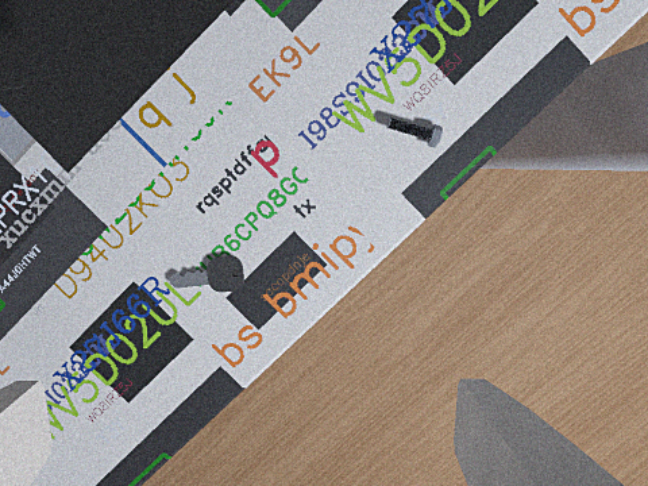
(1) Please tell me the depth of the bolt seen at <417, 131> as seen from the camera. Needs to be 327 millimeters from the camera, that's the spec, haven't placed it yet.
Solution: 247 millimeters
